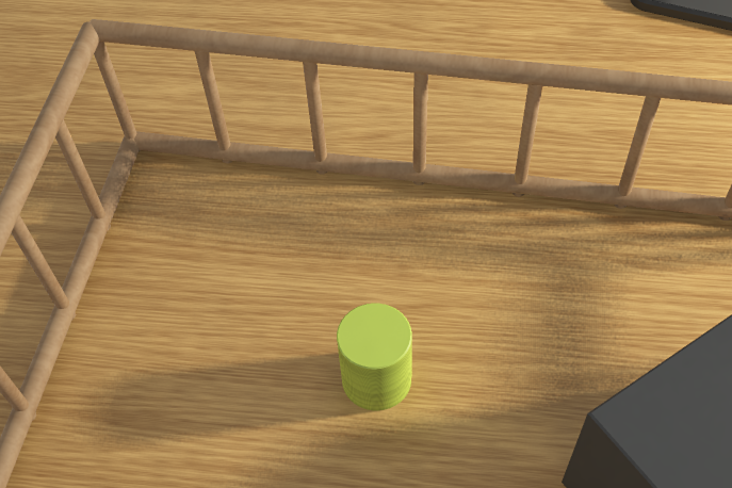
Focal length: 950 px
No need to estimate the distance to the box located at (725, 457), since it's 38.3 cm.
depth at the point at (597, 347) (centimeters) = 50.7
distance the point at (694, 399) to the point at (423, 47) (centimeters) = 32.9
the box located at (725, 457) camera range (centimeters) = 38.3
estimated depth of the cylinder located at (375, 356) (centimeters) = 45.4
